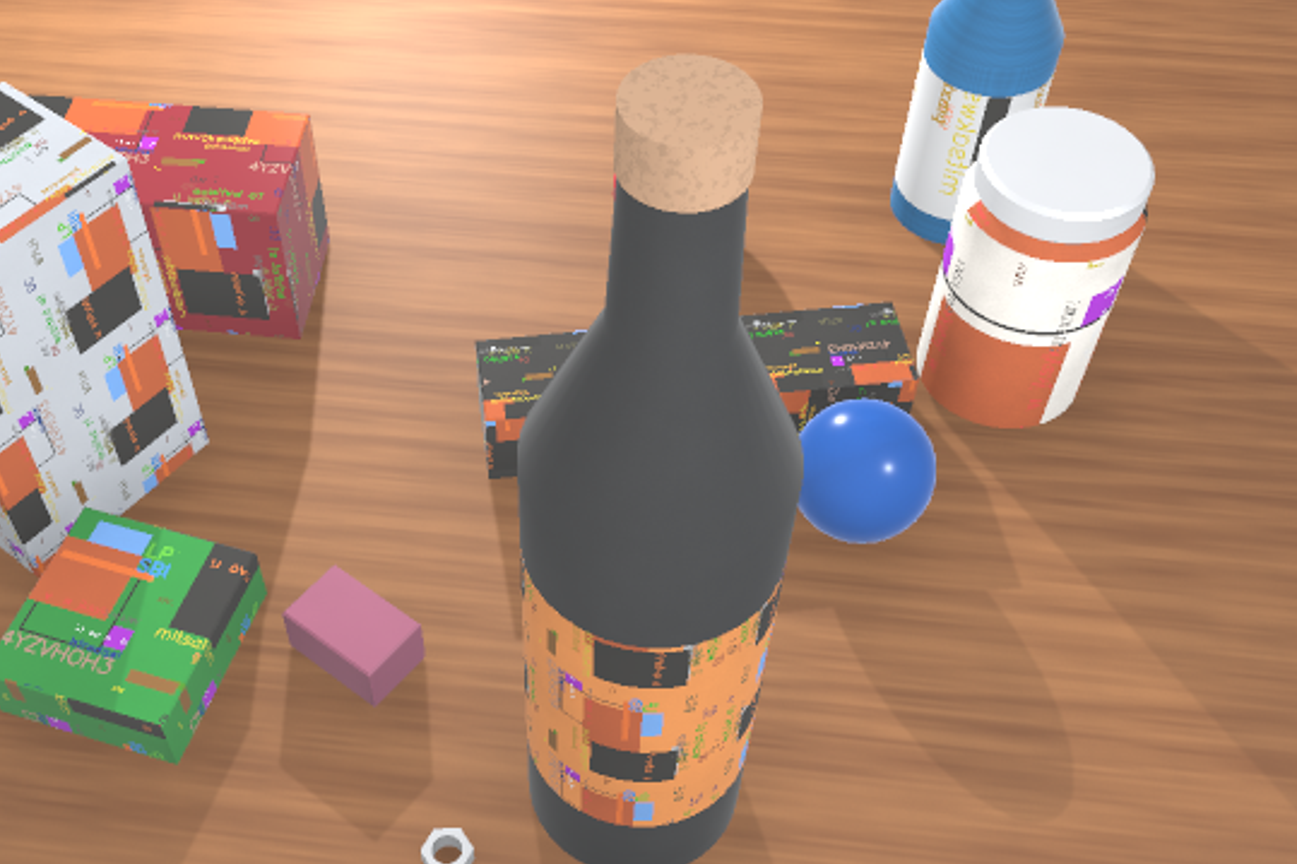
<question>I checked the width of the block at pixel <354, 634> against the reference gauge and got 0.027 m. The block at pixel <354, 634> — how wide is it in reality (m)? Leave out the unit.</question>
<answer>0.027</answer>
